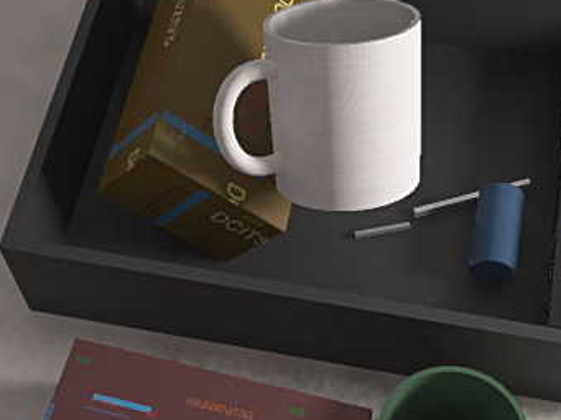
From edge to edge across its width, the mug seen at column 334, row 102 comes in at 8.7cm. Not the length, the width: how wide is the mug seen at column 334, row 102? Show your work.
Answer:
Real size ≈ 8.7 cm (as stated)
So the width is 8.7 cm.
